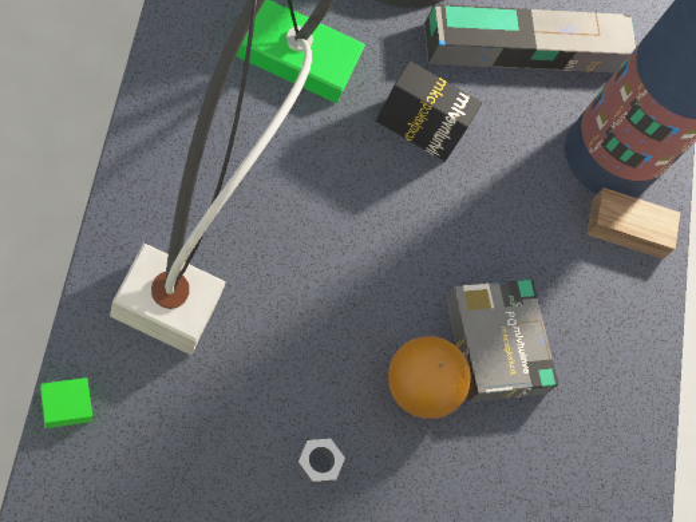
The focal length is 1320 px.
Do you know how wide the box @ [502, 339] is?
0.074 m

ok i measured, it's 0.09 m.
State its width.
0.09 m

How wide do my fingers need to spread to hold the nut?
0.039 m

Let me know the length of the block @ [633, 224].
0.093 m

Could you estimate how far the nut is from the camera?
1.252 m

